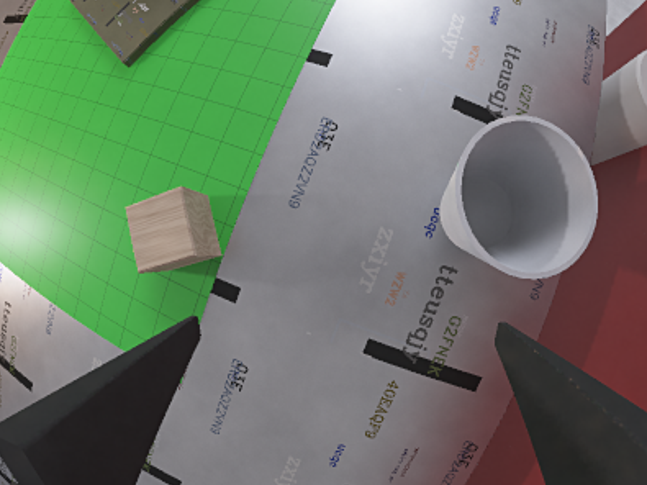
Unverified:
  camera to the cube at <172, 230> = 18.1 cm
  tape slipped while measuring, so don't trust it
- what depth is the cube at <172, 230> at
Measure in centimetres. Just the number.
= 22.7
